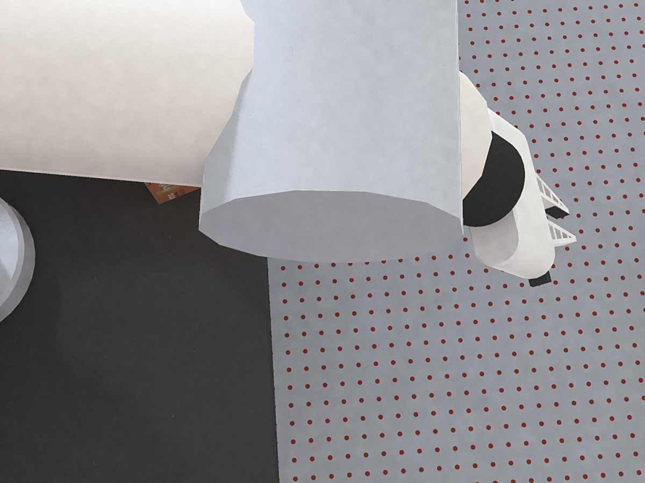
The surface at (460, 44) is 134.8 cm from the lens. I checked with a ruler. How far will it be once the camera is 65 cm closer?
69.8 cm
